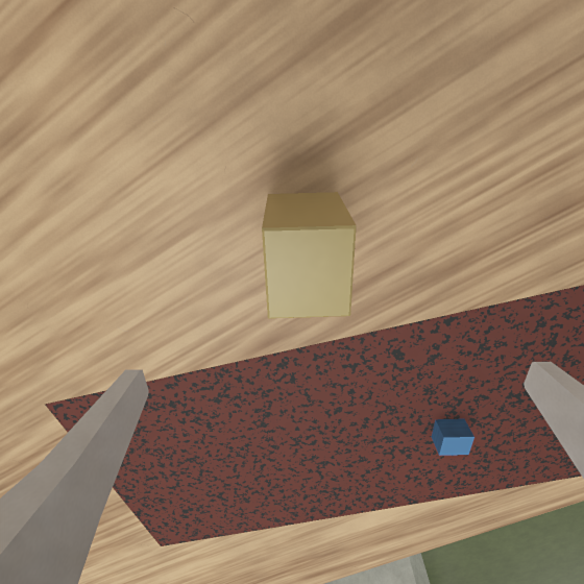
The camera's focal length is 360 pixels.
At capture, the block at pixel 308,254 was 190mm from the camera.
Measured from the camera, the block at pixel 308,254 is 190mm away.
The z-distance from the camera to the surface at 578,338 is 314mm.
